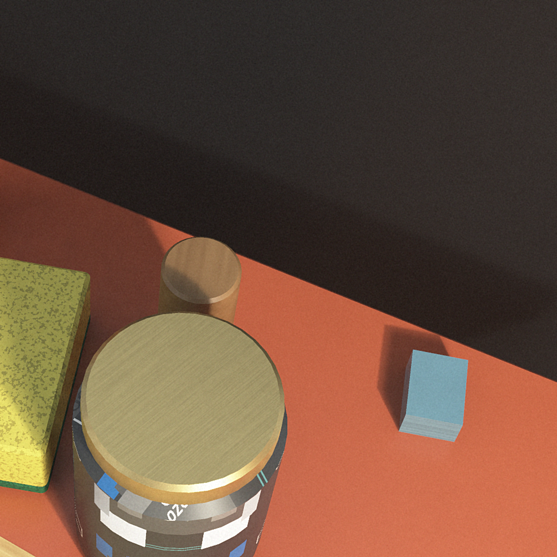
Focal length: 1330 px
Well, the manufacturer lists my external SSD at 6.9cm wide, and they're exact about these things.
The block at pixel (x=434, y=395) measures 2.9cm across.
